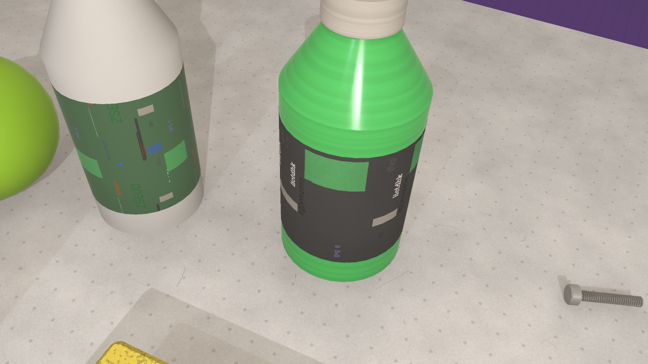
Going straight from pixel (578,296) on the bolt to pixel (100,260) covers 221 mm.
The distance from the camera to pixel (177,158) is 243 mm.
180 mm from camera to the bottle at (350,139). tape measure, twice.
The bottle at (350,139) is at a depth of 180 mm.
